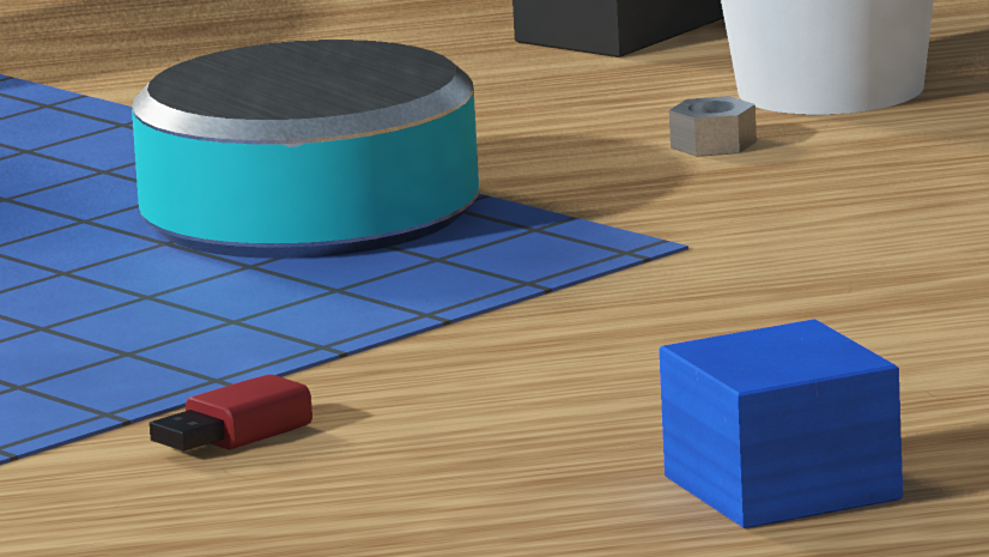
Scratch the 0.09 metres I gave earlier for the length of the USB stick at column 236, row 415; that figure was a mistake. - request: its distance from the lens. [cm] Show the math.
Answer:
Physical span ≈ 3.8 cm
Endpoints: (152, 440), (309, 393)
Span in pixels = √((309 − 152)² + (440 − 393)²) = 164 px
Focal length ≈ 6180 px
Depth = focal length × physical span / span in pixels = 6180 × 3.8 / 164 = 143.2 cm
